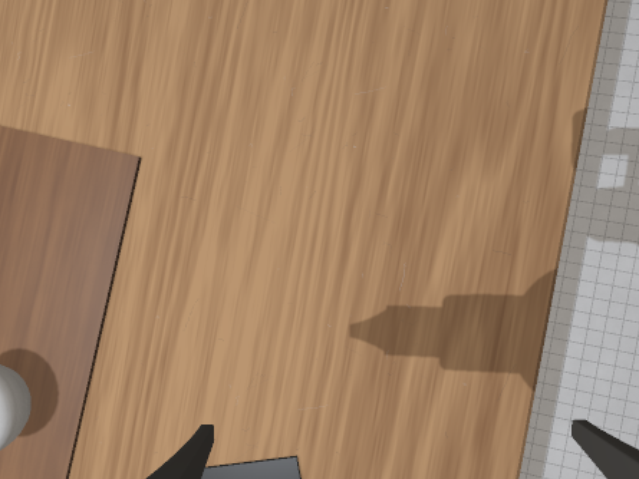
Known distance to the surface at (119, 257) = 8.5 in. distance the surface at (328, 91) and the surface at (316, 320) 3.5 in
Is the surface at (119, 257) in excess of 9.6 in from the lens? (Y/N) N
